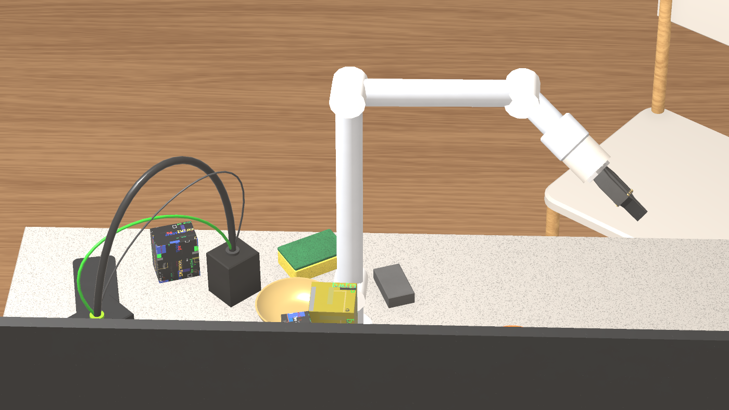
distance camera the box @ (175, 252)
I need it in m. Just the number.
3.95

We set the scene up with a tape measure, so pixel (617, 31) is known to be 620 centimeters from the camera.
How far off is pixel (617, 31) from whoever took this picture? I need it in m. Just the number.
6.2

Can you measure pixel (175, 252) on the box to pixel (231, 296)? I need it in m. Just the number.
0.13

